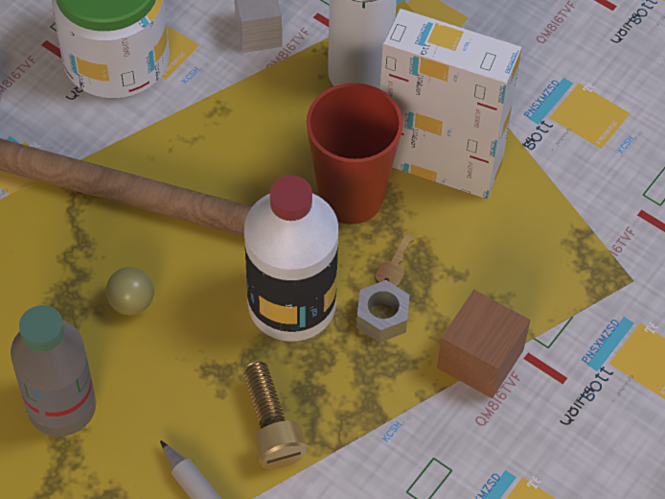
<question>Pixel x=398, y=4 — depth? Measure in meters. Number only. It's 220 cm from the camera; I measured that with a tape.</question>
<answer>2.2</answer>
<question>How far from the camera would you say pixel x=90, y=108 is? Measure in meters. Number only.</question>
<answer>2.11</answer>
